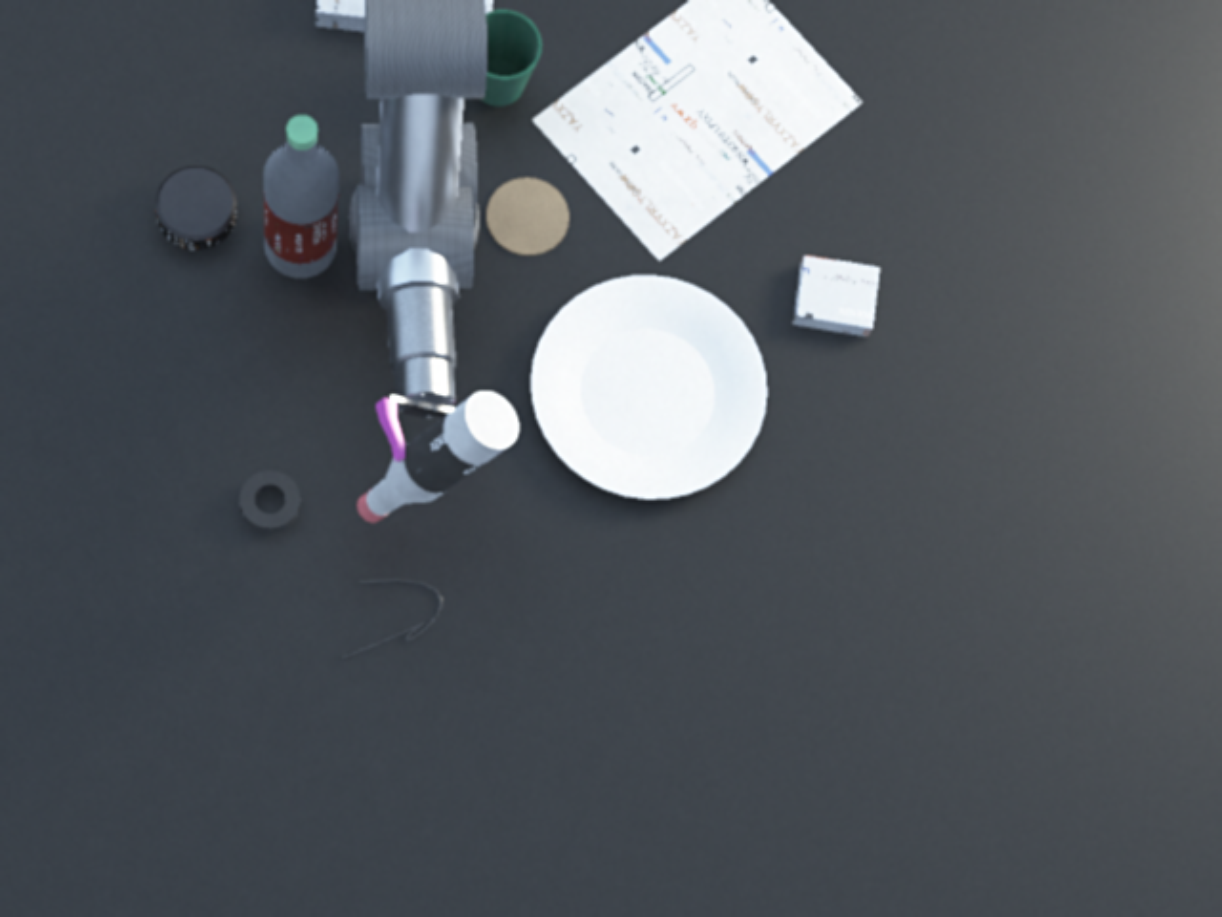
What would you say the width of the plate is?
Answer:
0.25 m
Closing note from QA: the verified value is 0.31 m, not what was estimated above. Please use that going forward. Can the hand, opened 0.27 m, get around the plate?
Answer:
No
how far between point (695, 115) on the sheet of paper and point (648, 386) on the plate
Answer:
0.4 m
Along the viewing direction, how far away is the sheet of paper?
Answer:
4.61 m
